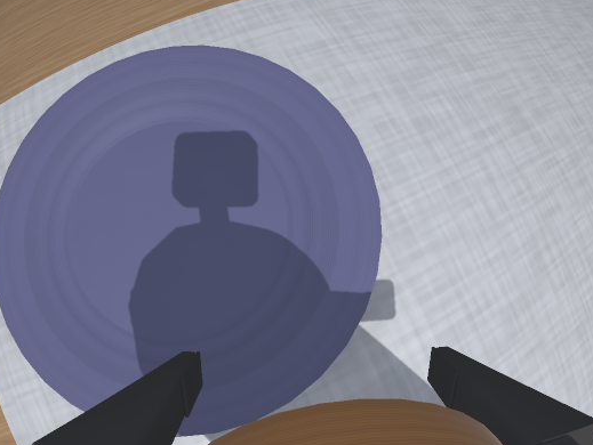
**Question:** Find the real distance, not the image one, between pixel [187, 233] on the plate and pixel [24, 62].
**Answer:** The segment joining pixel [187, 233] on the plate and pixel [24, 62] has a length of 122.3 cm.

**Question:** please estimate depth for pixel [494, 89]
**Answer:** The scene depth at pixel [494, 89] is 26.4 cm.

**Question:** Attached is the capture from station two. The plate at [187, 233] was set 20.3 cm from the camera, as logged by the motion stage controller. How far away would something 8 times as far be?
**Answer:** That would be 162.4 cm.

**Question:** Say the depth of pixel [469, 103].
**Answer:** Along the camera's viewing axis, pixel [469, 103] is 25.7 cm out.

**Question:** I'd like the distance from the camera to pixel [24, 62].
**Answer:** The distance between the lens and pixel [24, 62] is 91.1 cm.

